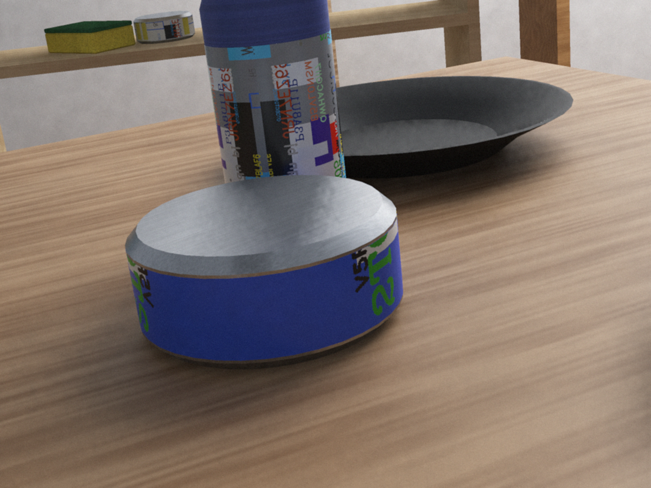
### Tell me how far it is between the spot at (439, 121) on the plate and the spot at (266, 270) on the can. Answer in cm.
28

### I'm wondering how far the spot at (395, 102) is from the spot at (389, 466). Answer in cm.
35

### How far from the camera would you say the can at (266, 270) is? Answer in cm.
25

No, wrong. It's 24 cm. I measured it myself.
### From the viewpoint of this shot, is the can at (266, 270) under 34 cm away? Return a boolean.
true

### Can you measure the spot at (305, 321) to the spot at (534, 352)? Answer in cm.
6

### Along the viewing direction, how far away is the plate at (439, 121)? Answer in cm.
49

